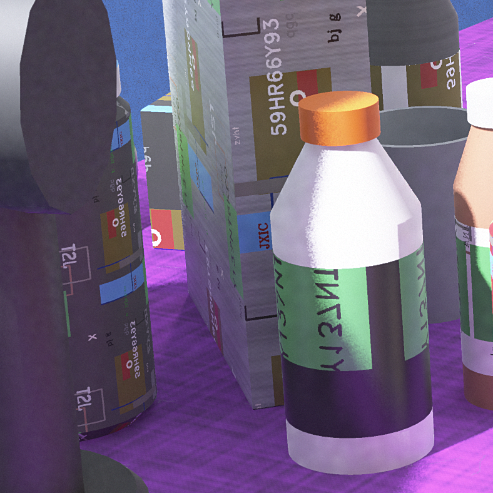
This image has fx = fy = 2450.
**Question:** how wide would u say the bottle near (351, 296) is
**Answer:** Around 5.7 centimeters

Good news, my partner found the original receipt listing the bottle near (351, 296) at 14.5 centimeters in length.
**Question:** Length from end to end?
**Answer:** 14.5 centimeters

